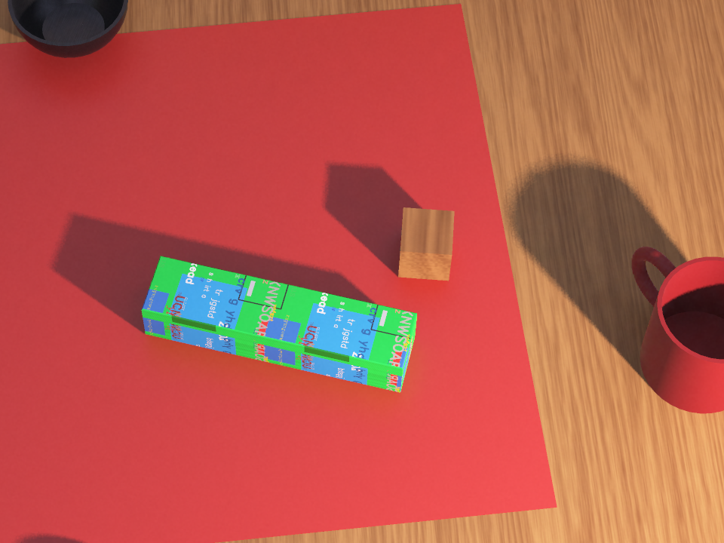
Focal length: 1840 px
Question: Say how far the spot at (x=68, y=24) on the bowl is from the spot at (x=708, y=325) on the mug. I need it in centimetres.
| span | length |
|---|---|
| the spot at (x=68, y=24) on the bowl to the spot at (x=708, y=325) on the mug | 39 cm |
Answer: 39

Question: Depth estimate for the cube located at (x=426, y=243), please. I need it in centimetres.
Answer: 94

